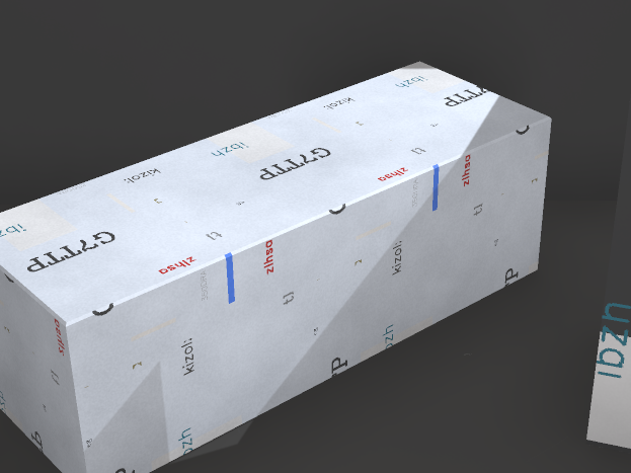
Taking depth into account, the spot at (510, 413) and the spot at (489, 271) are 7.2 centimeters apart.
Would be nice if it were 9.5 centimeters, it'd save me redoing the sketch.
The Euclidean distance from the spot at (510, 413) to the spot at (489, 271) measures 7.2 centimeters.
